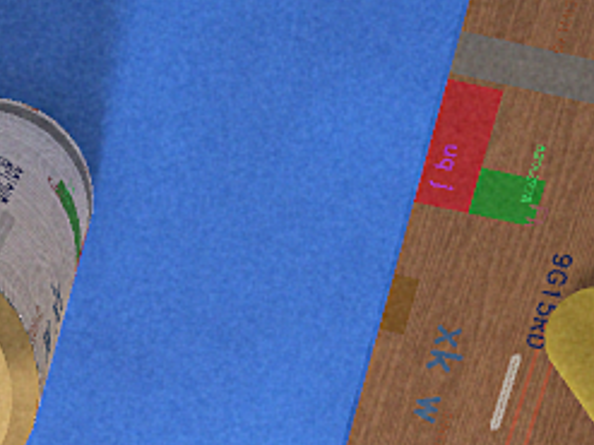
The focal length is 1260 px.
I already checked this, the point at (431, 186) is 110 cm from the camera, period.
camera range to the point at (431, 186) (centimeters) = 110
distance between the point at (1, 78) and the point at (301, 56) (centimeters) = 8
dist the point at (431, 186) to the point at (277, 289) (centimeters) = 75.6
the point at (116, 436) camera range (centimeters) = 36.4
